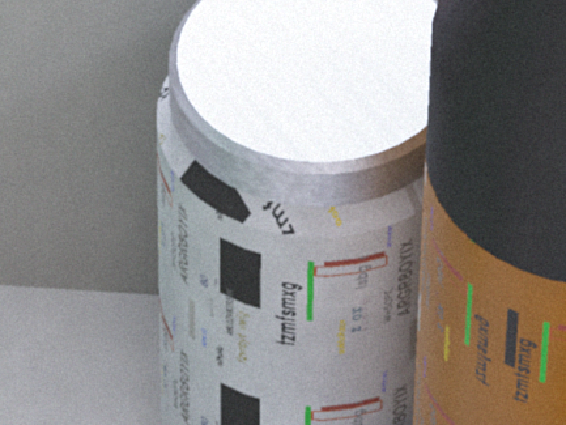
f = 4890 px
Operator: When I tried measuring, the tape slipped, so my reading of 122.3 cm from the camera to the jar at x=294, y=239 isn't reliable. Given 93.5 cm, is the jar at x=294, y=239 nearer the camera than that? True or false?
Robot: False.
